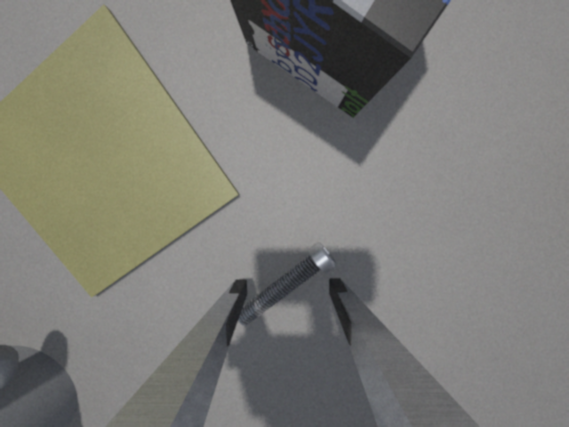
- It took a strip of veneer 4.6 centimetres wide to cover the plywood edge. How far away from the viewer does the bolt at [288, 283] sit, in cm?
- 11.5 centimetres
